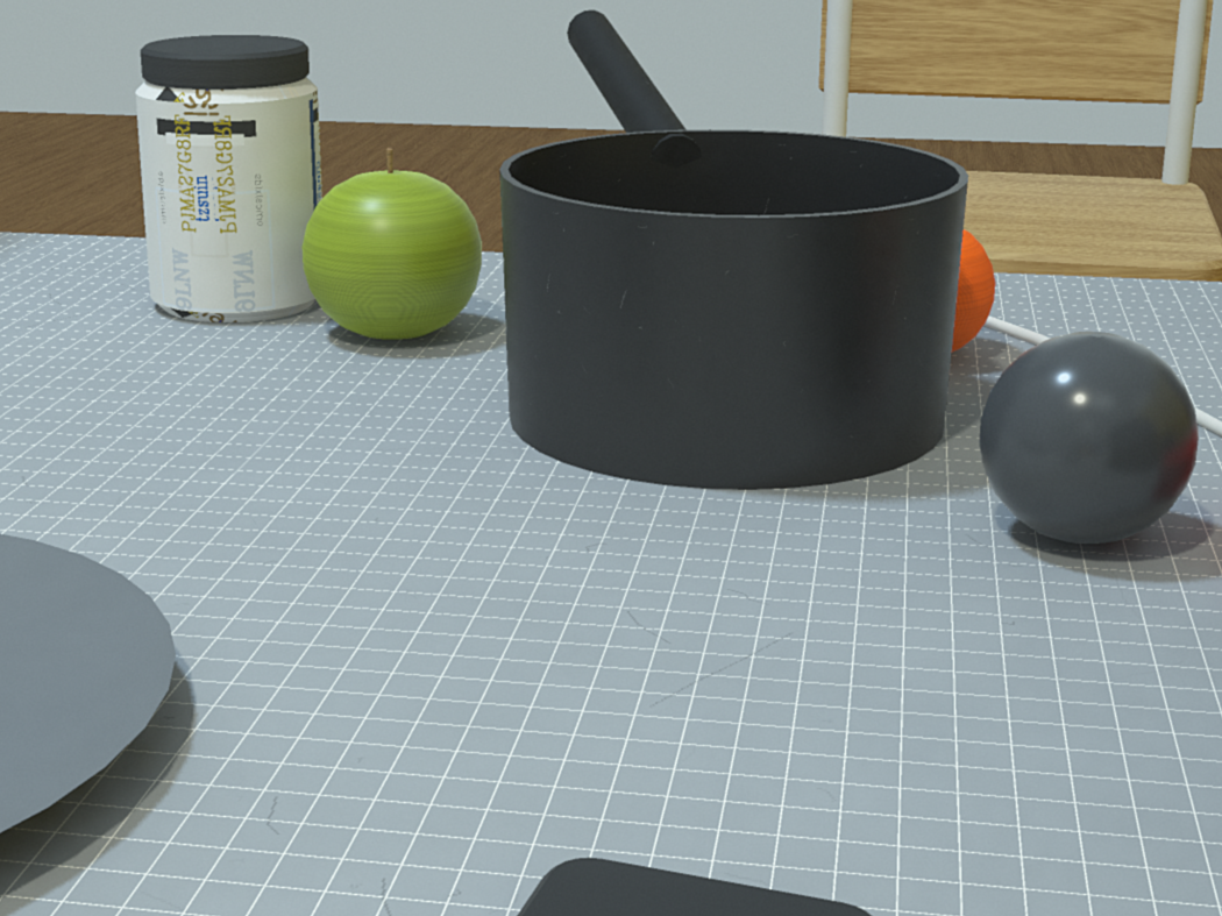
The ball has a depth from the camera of 57.8 cm.
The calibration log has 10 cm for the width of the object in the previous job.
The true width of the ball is 6.5 cm.
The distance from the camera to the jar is 84 cm.
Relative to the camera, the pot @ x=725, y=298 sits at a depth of 63.9 cm.
